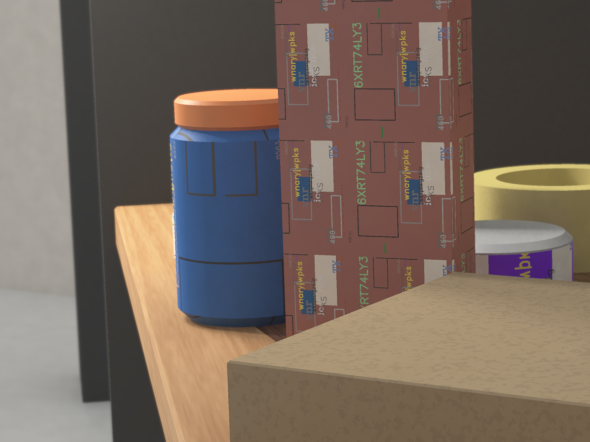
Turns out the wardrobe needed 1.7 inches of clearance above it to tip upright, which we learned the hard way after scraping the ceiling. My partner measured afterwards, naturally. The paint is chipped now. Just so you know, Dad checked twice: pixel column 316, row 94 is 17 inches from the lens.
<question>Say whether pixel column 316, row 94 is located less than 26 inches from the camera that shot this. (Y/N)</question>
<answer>Y</answer>
